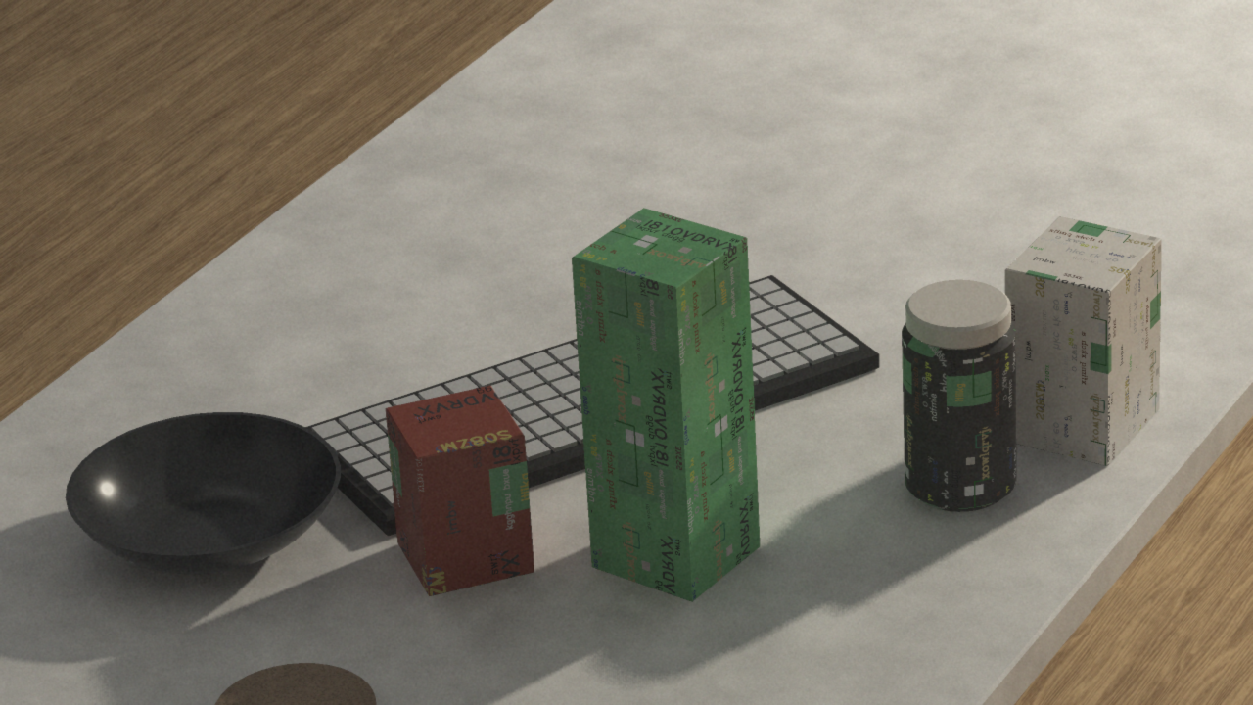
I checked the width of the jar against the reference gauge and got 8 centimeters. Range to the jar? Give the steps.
Physical span ≈ 8.0 cm (as stated)
Endpoints: (903, 396), (1015, 396)
Span in the image = 1015 − 903 = 112 px
Focal length ≈ 4120 px
Distance from the camera = focal length × physical span / span in the image = 4120 × 8.0 / 112 = 294.3 cm
